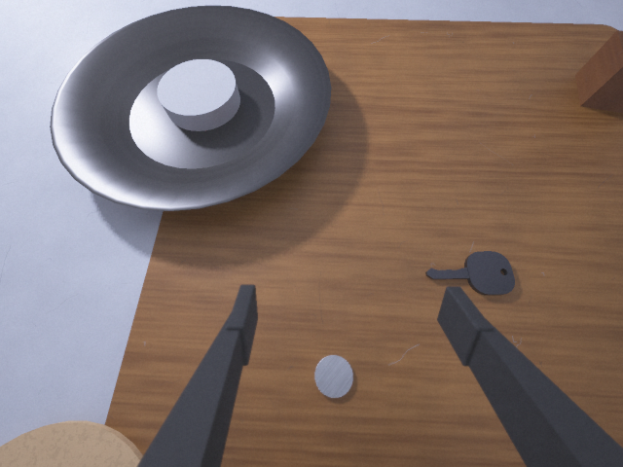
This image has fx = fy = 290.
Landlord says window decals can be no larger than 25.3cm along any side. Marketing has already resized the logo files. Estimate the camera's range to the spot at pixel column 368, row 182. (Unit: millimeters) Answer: Maybe 193 mm.
